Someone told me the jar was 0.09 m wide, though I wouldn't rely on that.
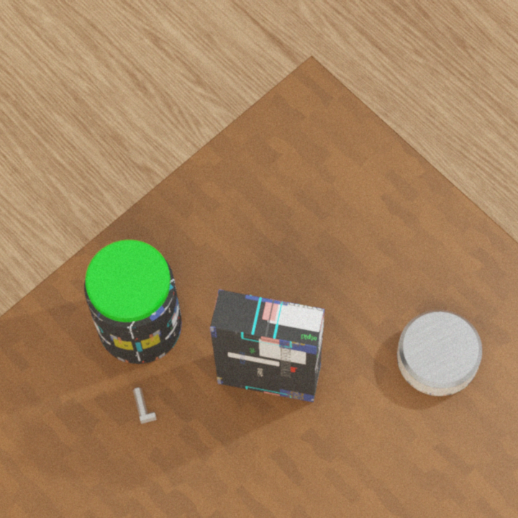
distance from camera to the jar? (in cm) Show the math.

True size ≈ 8.6 cm
Endpoints: (90, 312), (176, 291)
Size in the image = √((176 - 90)² + (312 - 291)²) = 89 px
Focal length ≈ 1490 px
Distance from the camera = focal length · true size / size in the image = 1490 · 8.6 / 89 = 144.0 cm
